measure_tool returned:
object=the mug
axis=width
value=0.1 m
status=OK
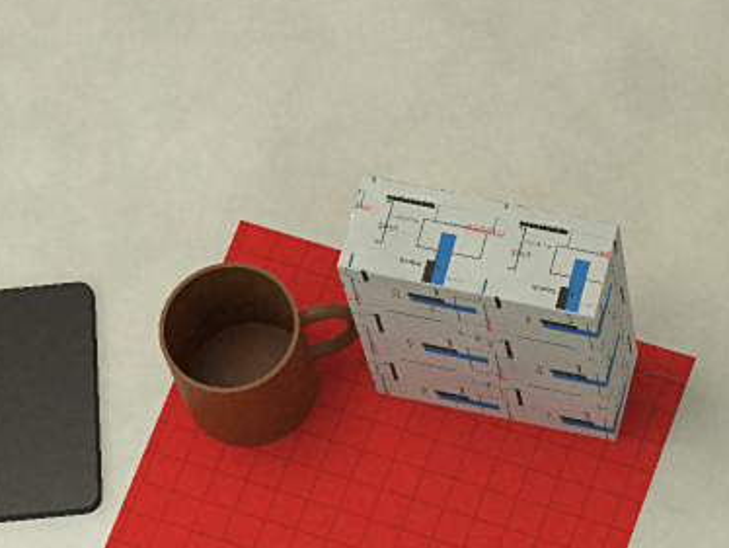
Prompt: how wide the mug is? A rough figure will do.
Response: 0.1 m

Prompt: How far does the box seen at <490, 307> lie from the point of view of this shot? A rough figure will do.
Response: About 2 m

